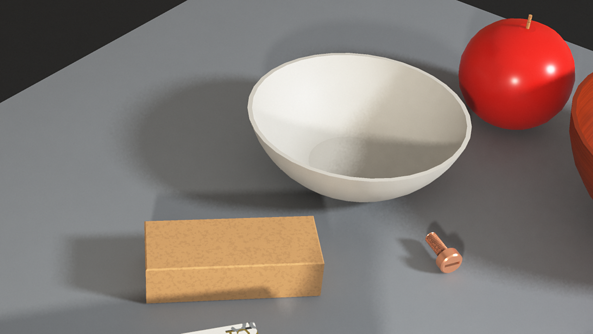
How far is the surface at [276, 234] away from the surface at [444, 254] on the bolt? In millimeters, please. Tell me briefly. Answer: Straight line: 104 mm.
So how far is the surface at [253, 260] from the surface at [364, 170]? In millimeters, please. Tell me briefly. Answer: roughly 142 mm
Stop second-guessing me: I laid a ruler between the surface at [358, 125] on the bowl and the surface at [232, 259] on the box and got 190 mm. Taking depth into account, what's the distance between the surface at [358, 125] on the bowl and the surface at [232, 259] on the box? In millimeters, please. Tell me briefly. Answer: According to the information above, 190 mm.
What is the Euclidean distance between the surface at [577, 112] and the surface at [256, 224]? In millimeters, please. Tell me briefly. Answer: Straight line: 232 mm.
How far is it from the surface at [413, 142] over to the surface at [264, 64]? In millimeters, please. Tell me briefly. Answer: Straight line: 152 mm.
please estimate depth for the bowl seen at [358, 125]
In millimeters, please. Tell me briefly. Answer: 726 mm from the camera.
